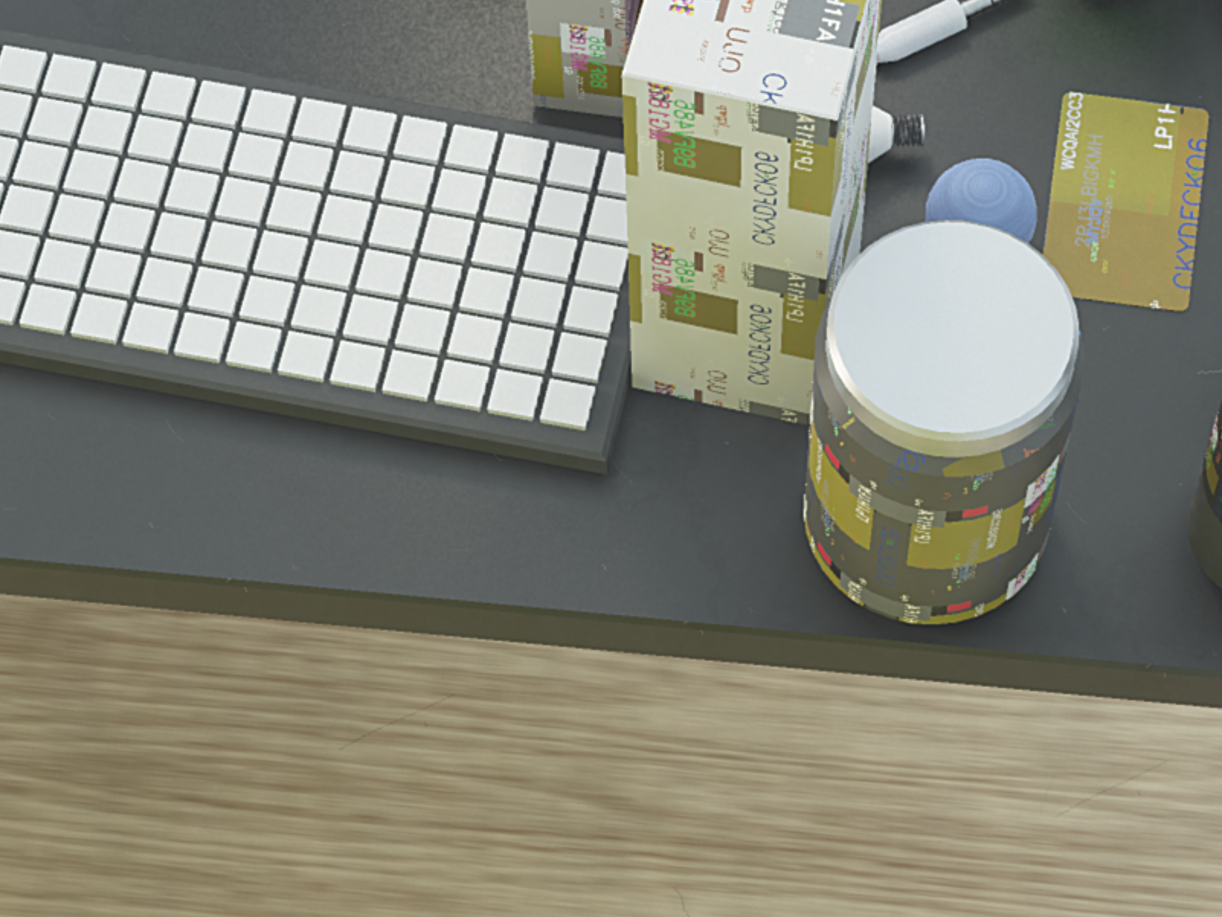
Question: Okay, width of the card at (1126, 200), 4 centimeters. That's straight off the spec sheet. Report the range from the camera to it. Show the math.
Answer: Real span ≈ 4.0 cm, as given
Edges: (1052, 192), (1197, 211)
Apparent span = sqrt((1197 - 1052)^2 + (211 - 192)^2) = 146 px
Focal length ≈ 3490 px
Depth = focal length * real span / apparent span = 3490 * 4.0 / 146 = 95.6 cm
